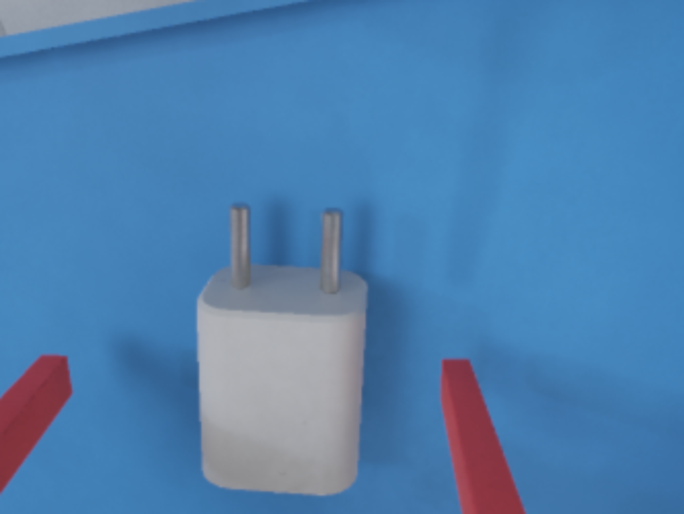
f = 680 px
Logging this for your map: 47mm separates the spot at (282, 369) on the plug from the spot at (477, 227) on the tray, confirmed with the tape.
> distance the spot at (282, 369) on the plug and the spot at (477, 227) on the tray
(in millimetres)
47 mm
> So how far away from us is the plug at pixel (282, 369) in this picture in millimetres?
122 mm
